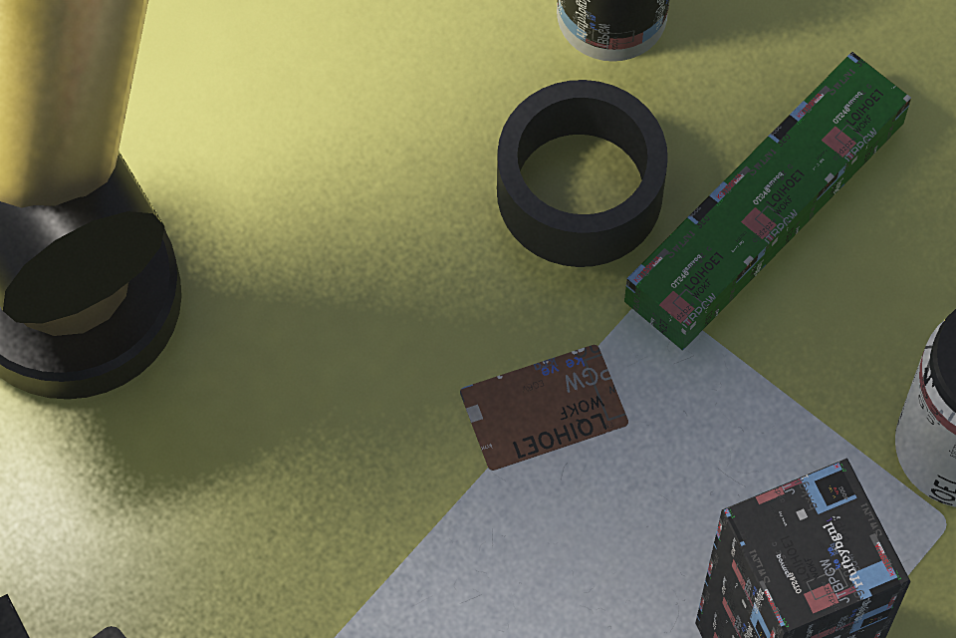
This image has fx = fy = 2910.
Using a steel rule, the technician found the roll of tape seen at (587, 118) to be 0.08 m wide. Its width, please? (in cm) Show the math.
Real span ≈ 8.0 cm, as given
Answer: 8.0 cm
